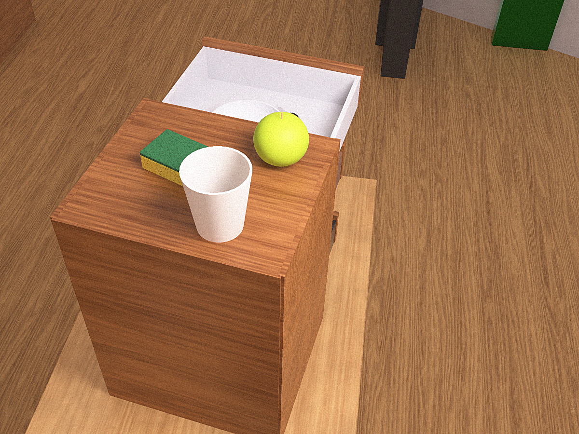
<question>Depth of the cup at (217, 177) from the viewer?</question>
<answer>approx. 87.7 centimetres</answer>
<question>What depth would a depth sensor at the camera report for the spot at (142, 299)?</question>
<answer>approx. 95.9 centimetres</answer>
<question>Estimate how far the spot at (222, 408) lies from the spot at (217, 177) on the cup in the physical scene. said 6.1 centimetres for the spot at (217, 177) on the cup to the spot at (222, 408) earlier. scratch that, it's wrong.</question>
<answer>approx. 44.4 centimetres</answer>
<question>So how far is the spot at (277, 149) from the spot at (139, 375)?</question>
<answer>approx. 47.4 centimetres</answer>
